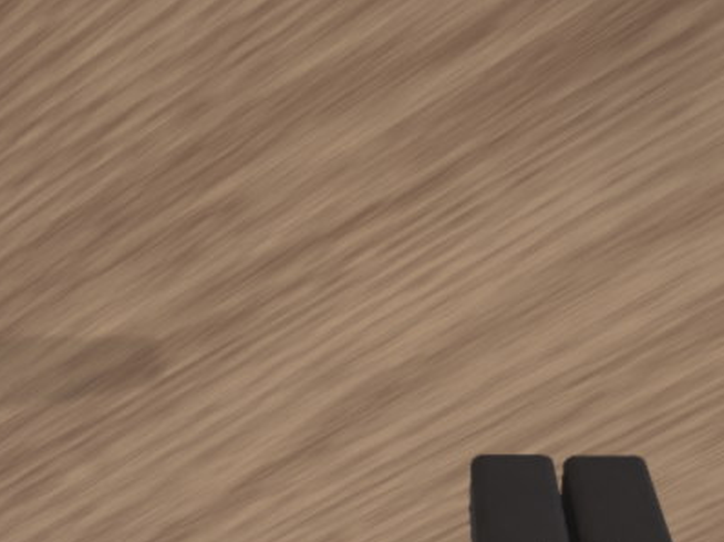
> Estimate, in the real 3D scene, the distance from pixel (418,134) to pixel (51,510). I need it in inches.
3.9 inches
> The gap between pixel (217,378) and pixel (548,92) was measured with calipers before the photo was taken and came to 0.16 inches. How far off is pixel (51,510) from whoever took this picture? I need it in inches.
7.2 inches
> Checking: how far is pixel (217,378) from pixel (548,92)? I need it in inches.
0.16 inches can't be right. It looks like about 2.9 inches.
